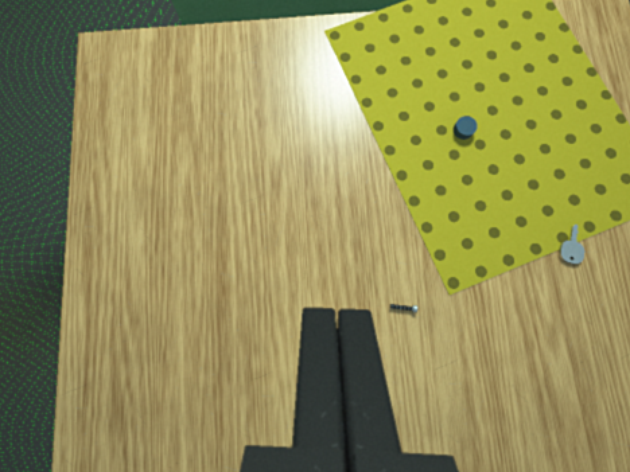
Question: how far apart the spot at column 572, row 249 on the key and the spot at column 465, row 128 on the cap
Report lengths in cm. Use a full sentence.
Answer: A string stretched from the spot at column 572, row 249 on the key to the spot at column 465, row 128 on the cap would measure 16.4 centimetres.

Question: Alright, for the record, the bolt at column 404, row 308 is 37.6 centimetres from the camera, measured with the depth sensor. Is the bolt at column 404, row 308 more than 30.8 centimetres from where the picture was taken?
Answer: yes

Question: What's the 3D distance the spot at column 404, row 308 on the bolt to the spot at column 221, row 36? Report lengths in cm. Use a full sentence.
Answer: The spot at column 404, row 308 on the bolt and the spot at column 221, row 36 are 37 centimetres apart.

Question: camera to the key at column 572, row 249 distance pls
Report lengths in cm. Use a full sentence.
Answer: The camera is separated from the key at column 572, row 249 by 38.9 centimetres.

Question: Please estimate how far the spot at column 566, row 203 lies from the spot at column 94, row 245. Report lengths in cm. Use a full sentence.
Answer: The straight-line distance between the spot at column 566, row 203 and the spot at column 94, row 245 is 49.6 centimetres.

